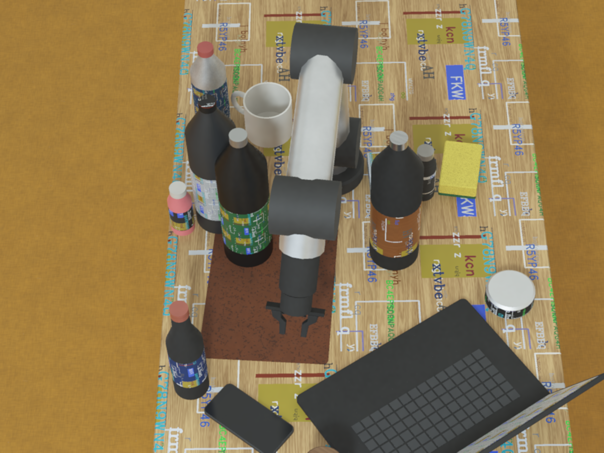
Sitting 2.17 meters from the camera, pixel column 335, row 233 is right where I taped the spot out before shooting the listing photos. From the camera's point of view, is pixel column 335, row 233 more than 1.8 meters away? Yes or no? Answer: Yes.
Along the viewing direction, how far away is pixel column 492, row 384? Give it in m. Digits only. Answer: 2.36
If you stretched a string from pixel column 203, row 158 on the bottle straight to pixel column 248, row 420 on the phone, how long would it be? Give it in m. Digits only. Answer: 0.45
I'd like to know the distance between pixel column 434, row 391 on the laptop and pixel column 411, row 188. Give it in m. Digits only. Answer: 0.34
